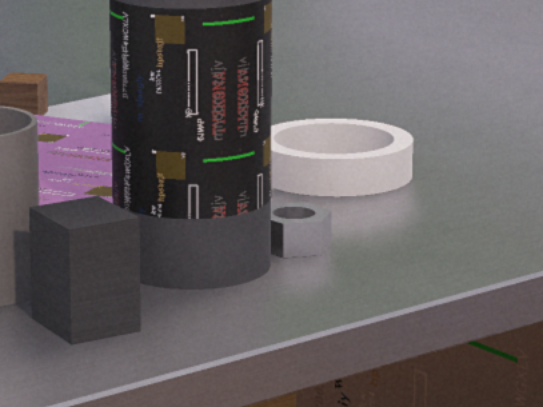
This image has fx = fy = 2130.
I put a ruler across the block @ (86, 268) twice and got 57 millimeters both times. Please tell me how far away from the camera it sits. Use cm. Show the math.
True span ≈ 5.7 cm (from the question)
Endpoints: (31, 270), (139, 269)
Span in pixels = √((139 − 31)² + (270 − 269)²) = 108 px
Depth = focal length × true span ÷ span in pixels = 2130 × 5.7 ÷ 108 = 112.4 cm
